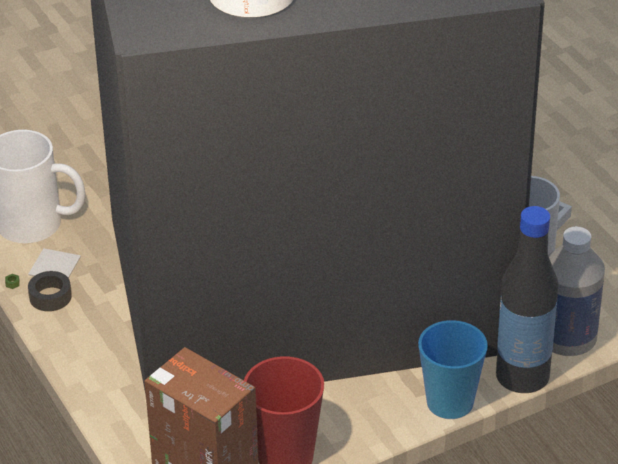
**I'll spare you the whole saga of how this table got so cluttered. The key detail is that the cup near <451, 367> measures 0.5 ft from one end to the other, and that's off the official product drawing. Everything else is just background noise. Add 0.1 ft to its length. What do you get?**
That would be 0.6 ft.

